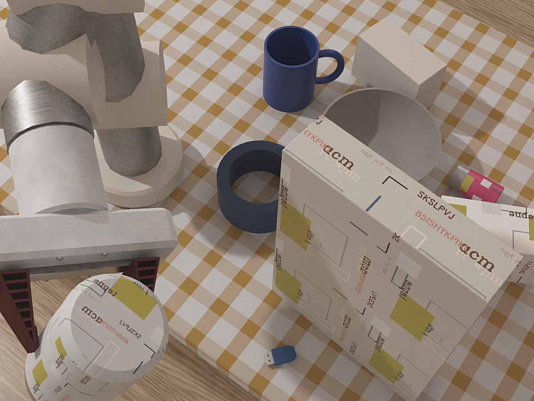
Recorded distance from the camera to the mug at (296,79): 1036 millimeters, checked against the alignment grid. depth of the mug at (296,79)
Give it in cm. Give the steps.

Depth ≈ 103.6 cm (as stated)
Answer: 103.6 cm
